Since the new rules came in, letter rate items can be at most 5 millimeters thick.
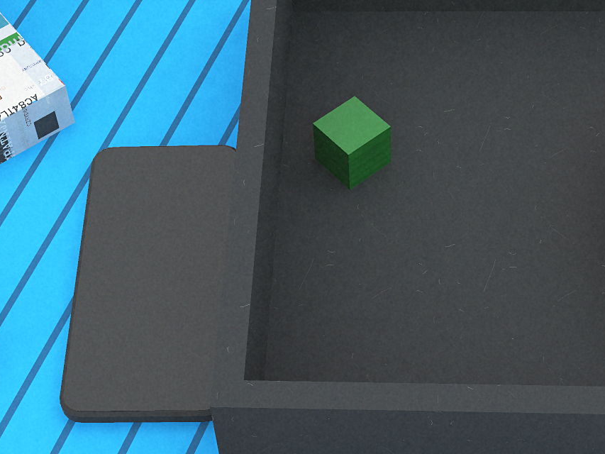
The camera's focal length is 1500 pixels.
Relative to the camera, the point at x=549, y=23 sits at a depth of 792 millimeters.
